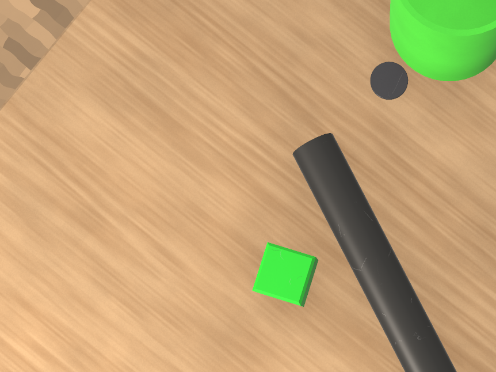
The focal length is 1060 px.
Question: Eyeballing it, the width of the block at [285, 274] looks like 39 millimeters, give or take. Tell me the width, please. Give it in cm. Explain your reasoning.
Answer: Depth ≈ 57.1 cm
Opposite edges: (260, 266), (310, 282)
Size in the image = sqrt((310 - 260)^2 + (282 - 266)^2) = 52 px
True size = depth * size in the image / focal length = 57.1 * 52 / 1060 = 2.8 cm
